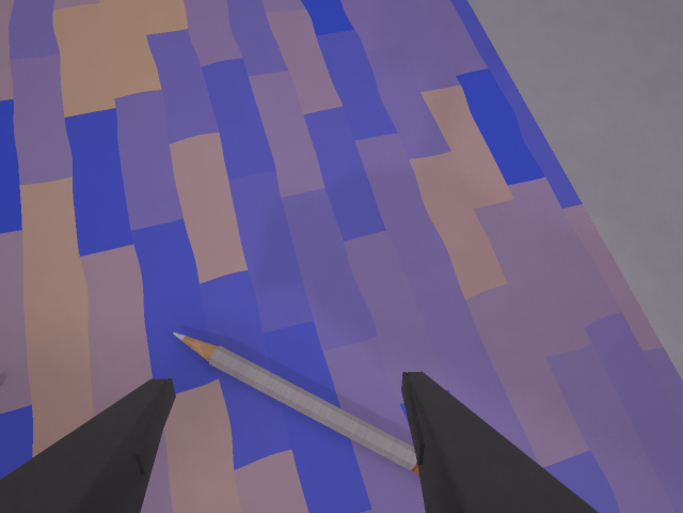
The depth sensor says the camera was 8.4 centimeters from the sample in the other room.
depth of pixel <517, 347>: 22.5 centimeters
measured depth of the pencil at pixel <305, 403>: 19.7 centimeters
